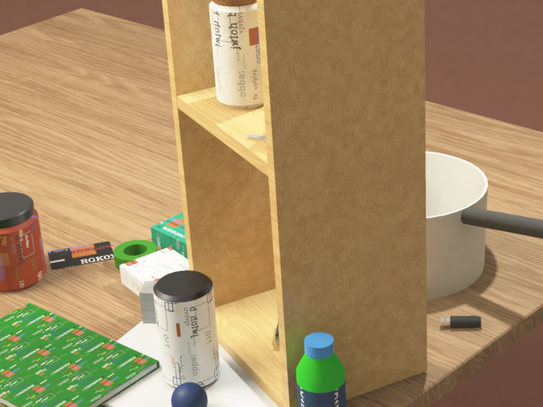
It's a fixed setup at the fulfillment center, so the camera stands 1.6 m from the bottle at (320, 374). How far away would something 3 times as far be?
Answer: 4.8 m
